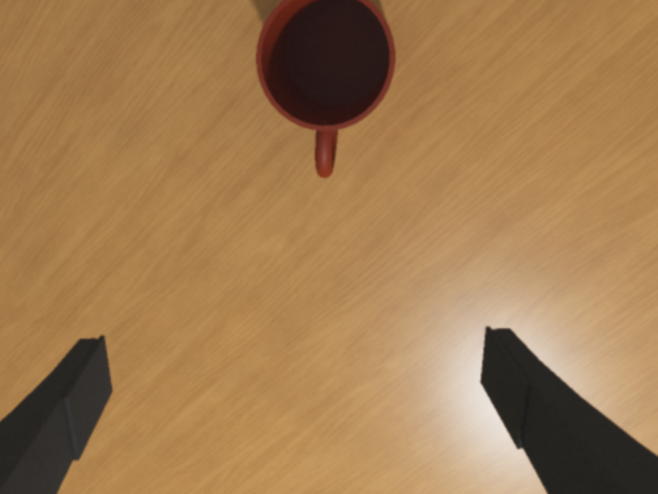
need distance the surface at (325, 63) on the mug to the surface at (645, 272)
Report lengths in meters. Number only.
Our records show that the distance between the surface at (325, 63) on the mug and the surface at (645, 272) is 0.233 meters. 0.233
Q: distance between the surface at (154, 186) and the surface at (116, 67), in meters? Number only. 0.077
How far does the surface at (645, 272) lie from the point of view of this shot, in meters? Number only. 0.369
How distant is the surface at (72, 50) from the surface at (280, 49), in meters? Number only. 0.136
